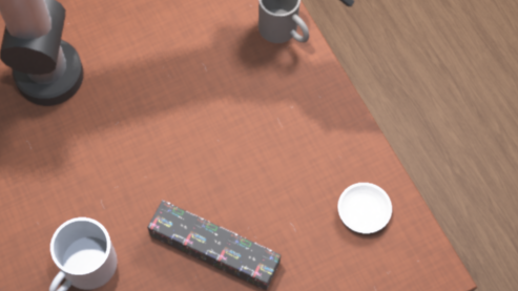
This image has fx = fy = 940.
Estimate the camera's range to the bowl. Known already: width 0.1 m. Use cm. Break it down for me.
Physical span: about 10.0 cm (your figure)
Opposite edges: (338, 207), (390, 207)
Span in the image = 390 - 338 = 52 px
Distance = focal length * physical span / span in the image = 940 * 10.0 / 52 = 180.8 cm
